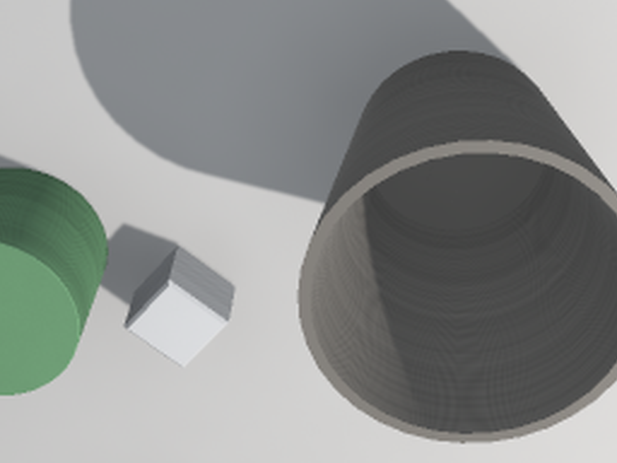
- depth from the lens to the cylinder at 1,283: 356 millimeters
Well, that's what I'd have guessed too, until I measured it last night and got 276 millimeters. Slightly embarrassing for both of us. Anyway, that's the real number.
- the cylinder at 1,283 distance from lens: 276 millimeters
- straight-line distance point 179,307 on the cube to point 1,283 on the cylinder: 42 millimeters
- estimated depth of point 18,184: 294 millimeters
